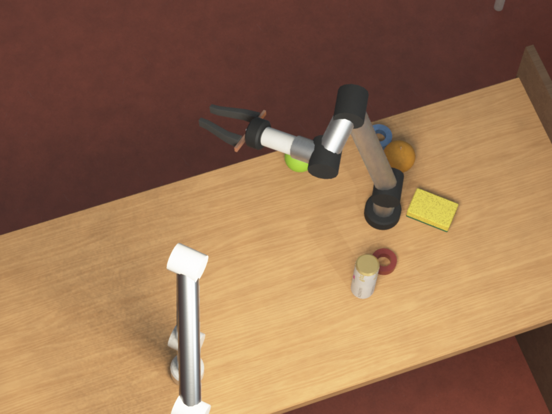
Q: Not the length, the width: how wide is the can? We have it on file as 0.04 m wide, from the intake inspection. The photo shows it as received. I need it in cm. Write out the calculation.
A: Physical span: about 4.0 cm (as stated)
No estimate is needed, so the answer is 4.0 cm.
